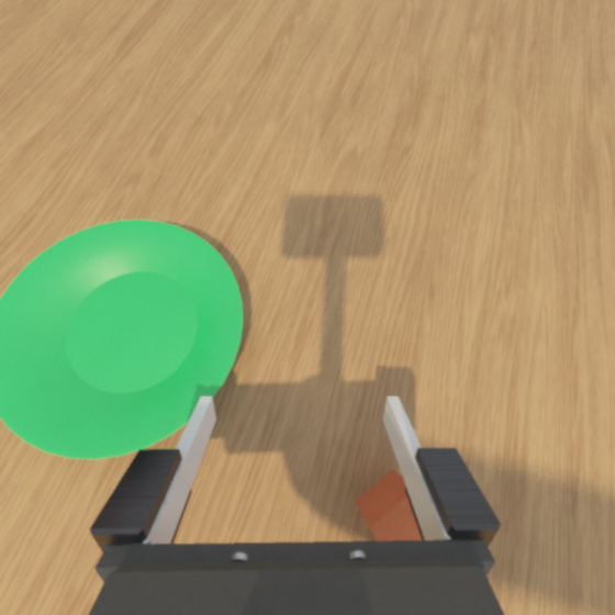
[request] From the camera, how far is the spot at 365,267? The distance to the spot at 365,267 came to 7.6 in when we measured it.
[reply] 7.6 in
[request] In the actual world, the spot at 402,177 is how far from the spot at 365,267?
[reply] 3.7 in
